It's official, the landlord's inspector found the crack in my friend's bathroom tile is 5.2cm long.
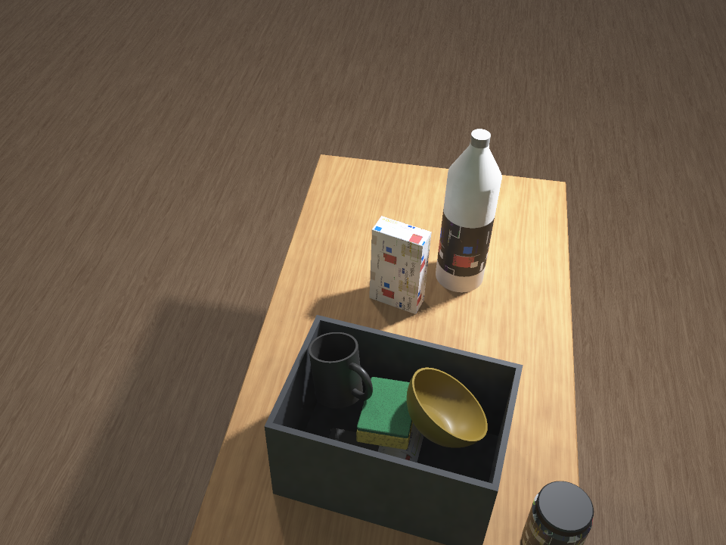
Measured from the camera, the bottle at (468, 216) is 125cm away.
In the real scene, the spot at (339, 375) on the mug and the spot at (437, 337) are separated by 32.1cm, point to point.
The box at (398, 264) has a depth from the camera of 127.3cm.
